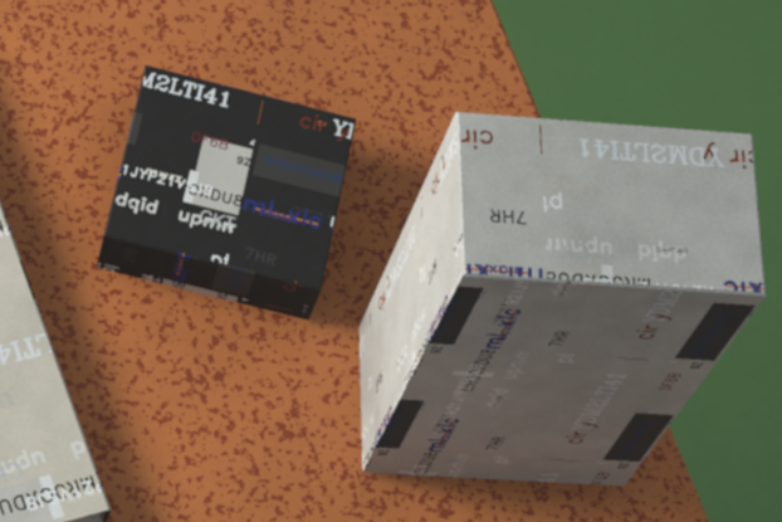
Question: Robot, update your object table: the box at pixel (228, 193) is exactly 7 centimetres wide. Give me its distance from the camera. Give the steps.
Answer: Actual size = 7.0 cm, as given
Edges: (121, 166), (334, 219)
Size in pixels = sqrt((334 - 121)**2 + (219 - 166)**2) = 219 px
Focal length ~ 2810 px
Distance from the camera = focal length * actual size / size in pixels = 2810 * 7.0 / 219 = 89.8 cm
